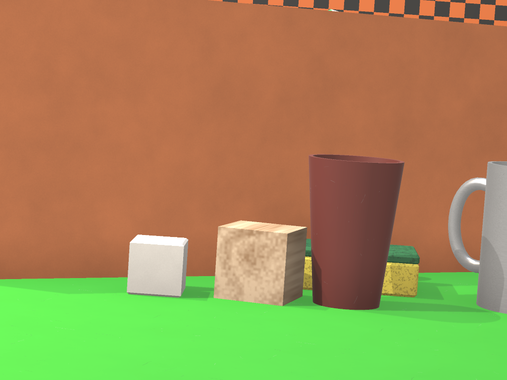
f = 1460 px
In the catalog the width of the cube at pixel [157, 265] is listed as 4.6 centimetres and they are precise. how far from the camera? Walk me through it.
Real size = 4.6 cm (from the question)
Opposite edges: (128, 264), (186, 268)
Size in pixels = sqrt((186 - 128)^2 + (268 - 264)^2) = 58 px
Distance = focal length * real size / size in pixels = 1460 * 4.6 / 58 = 115.8 cm
